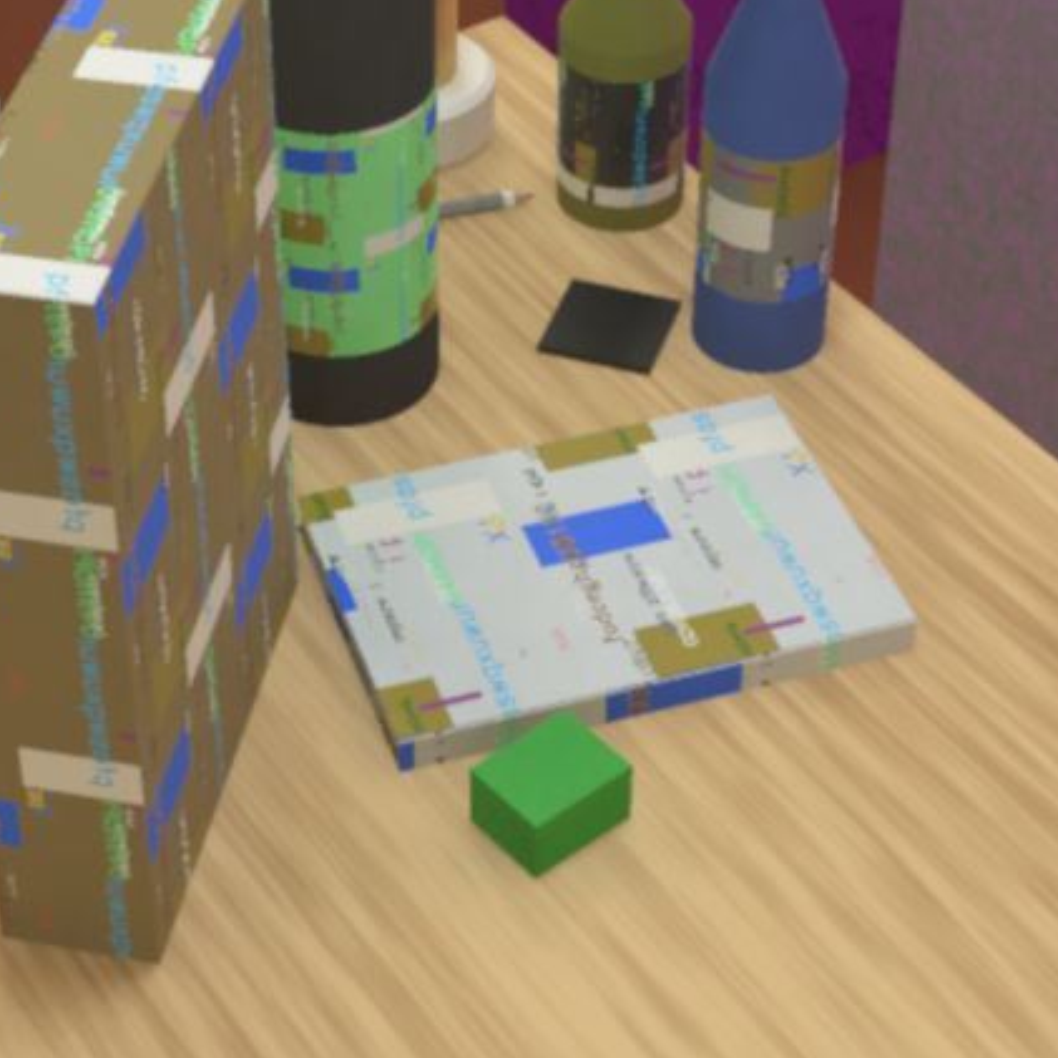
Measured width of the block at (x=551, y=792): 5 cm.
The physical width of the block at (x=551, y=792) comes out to 5 cm.
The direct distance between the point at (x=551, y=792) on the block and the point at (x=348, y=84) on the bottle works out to 26.4 cm.
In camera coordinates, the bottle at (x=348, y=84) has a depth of 105.3 cm.
